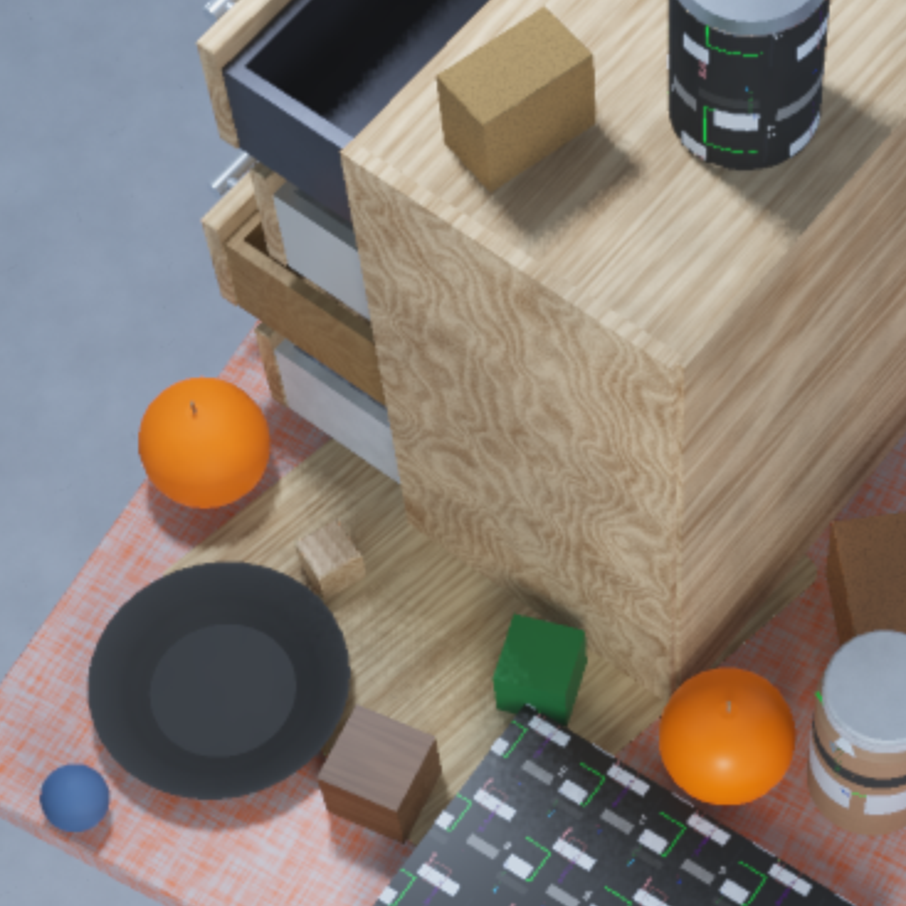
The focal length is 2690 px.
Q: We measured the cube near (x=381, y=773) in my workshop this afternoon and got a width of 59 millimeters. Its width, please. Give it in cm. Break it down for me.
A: True size ≈ 5.9 cm, as given
So the width is 5.9 cm.
